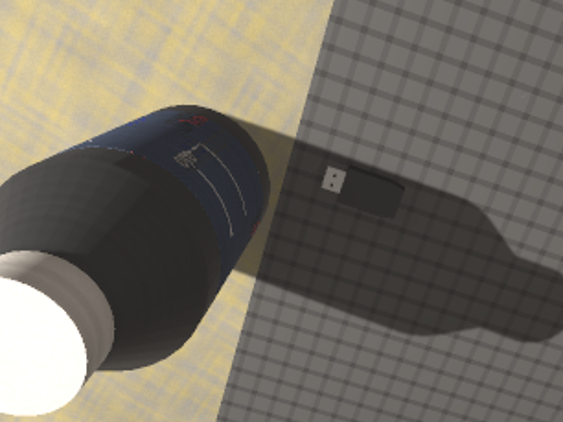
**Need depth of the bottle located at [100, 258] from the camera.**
approx. 138mm

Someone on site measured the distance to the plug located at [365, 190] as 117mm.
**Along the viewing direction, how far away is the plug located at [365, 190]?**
117mm

